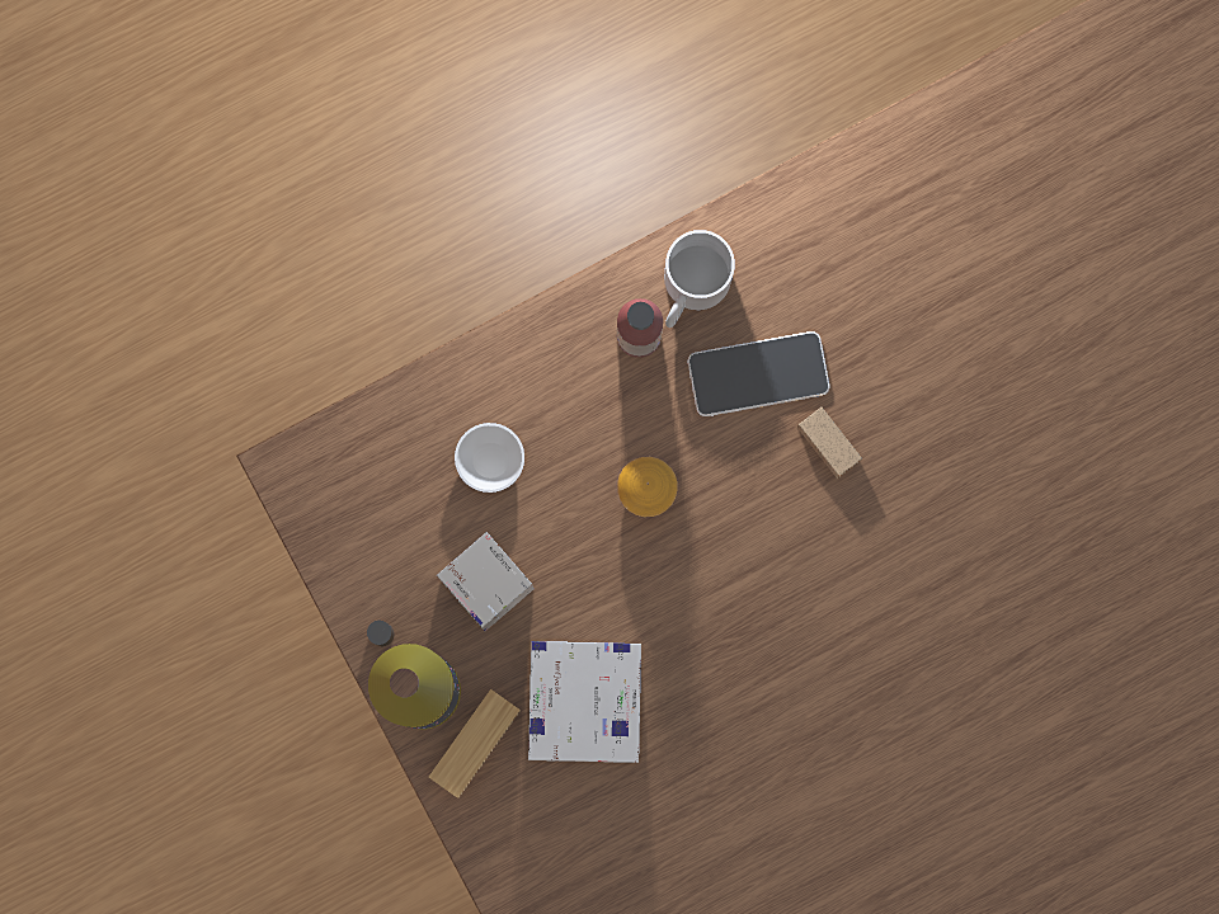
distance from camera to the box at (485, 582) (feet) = 10.3
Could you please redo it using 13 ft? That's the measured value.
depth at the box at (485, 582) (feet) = 13
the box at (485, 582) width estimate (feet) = 0.3
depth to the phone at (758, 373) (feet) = 13.4
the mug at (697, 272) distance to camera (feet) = 13.5
